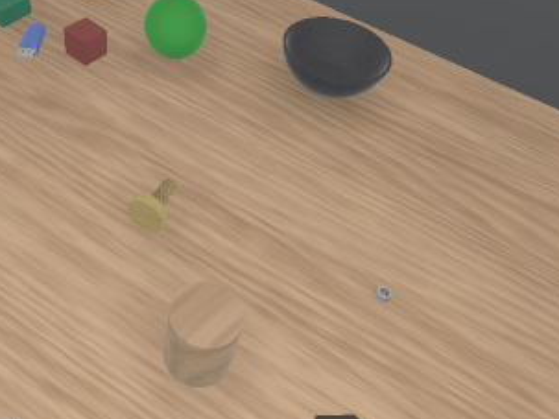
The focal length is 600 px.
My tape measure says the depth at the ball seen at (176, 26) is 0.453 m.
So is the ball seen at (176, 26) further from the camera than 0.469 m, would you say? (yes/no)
No.
